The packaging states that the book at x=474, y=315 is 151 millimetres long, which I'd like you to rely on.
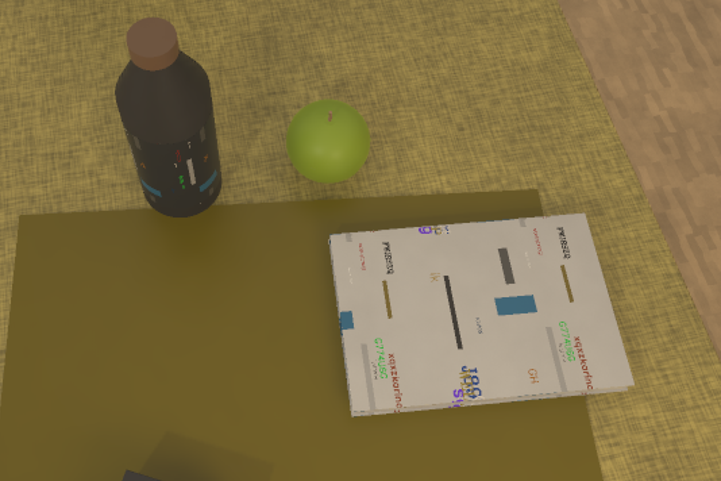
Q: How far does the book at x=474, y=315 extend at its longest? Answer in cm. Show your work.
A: Physical span = 15.1 cm (your figure)
So the length is 15.1 cm.
